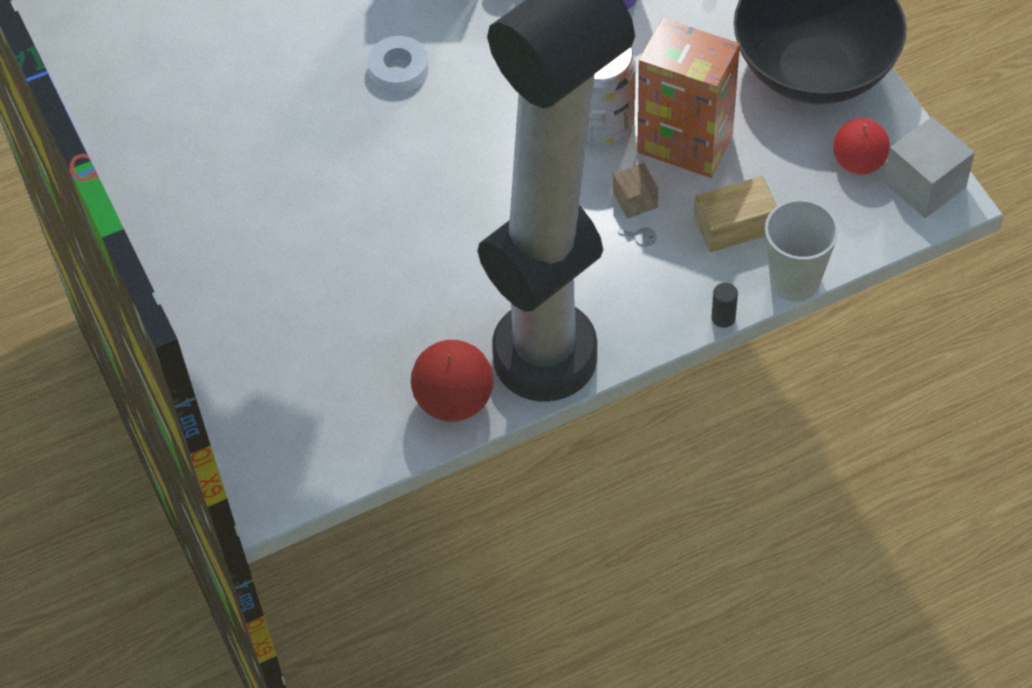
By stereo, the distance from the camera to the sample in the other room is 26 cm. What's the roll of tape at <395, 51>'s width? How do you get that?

Depth ~ 246.8 cm
Edges: (368, 68), (427, 60)
Size in the image = sqrt((427 - 368)**2 + (68 - 60)**2) = 60 px
Focal length ~ 2200 px
True size = depth * size in the image / focal length = 246.8 * 60 / 2200 = 6.7 cm
